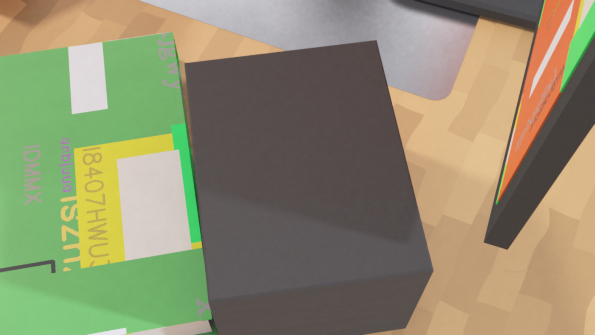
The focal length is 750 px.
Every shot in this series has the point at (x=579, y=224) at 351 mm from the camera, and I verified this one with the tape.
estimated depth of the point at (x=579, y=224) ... 351 mm
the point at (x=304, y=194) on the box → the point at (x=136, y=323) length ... 91 mm
